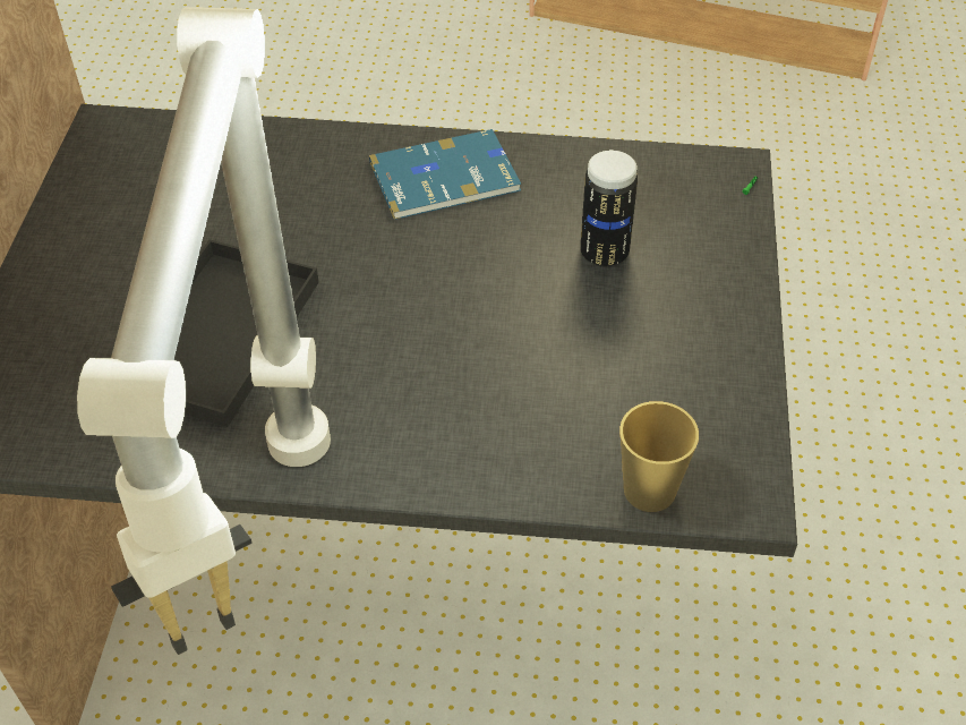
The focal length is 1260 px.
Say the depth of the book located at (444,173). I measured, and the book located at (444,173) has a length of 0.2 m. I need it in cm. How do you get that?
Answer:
Real size ~ 20.0 cm, as given
Edges: (381, 187), (507, 159)
Apparent size = sqrt((507 - 381)**2 + (187 - 159)**2) = 129 px
Depth = focal length * real size / apparent size = 1260 * 20.0 / 129 = 195.3 cm
